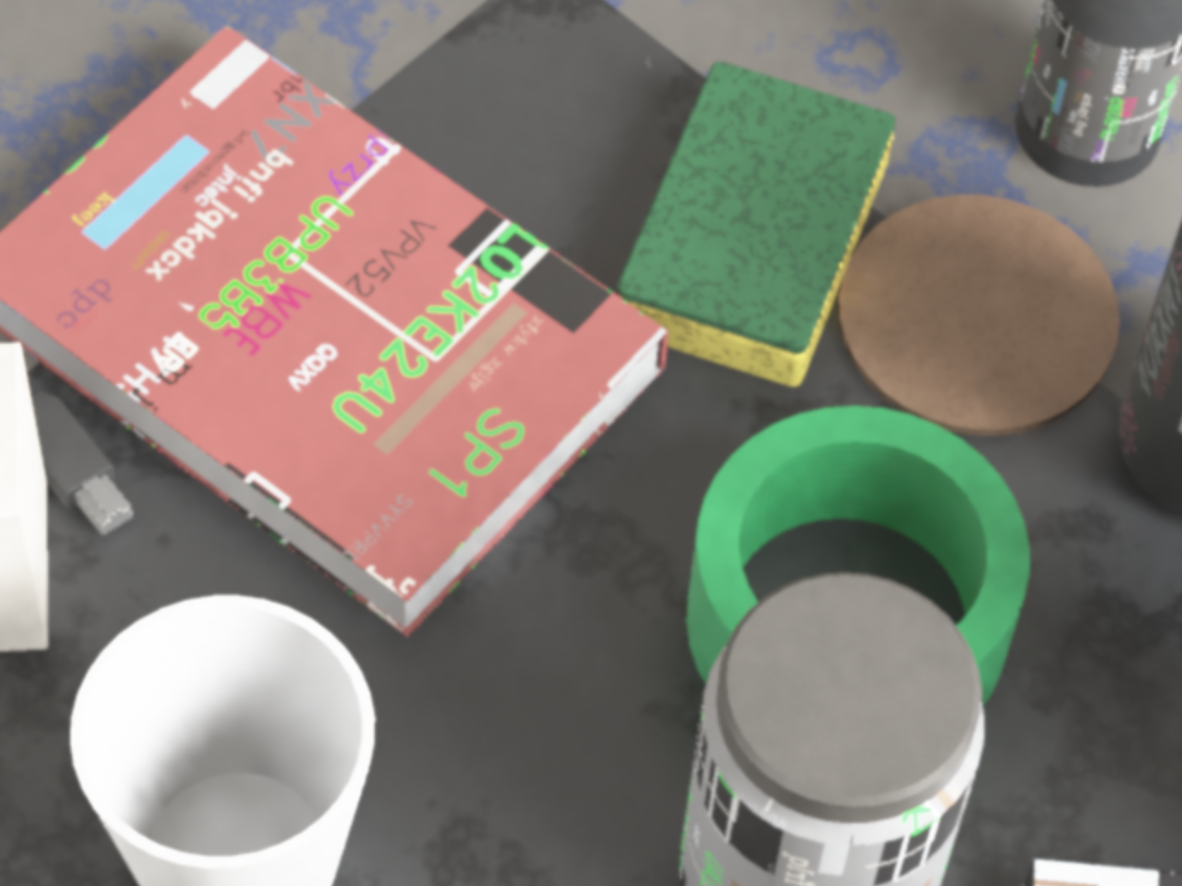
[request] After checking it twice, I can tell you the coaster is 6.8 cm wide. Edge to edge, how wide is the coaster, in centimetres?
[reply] 6.8 cm
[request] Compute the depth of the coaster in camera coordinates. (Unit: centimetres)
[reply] approx. 86 cm
